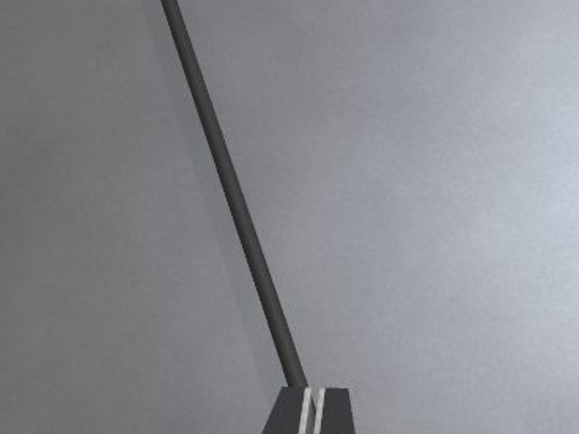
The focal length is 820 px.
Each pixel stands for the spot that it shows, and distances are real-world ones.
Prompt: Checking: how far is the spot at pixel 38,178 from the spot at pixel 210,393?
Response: About 6 cm

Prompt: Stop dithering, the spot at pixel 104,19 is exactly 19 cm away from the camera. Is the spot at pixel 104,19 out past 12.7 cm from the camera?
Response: Yes

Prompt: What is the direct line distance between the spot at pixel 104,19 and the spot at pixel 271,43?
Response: About 4 cm

